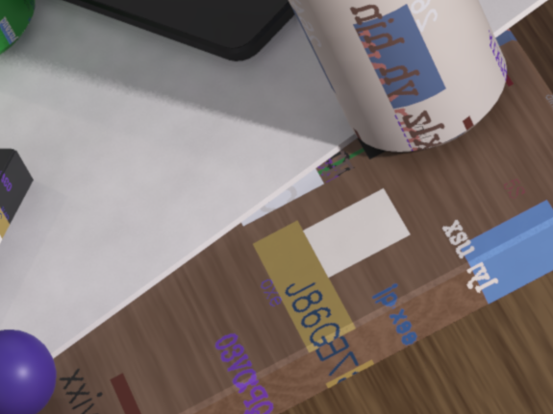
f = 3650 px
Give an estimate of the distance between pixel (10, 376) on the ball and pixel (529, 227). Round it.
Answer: 0.2 m.
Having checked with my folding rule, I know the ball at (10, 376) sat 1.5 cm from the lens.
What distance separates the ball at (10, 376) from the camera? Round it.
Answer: Roughly 1.5 m. The 1.5 cm figure must have the wrong number or unit.
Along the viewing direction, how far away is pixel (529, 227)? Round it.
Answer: 1.5 m.
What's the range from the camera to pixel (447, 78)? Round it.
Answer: 1.6 m.
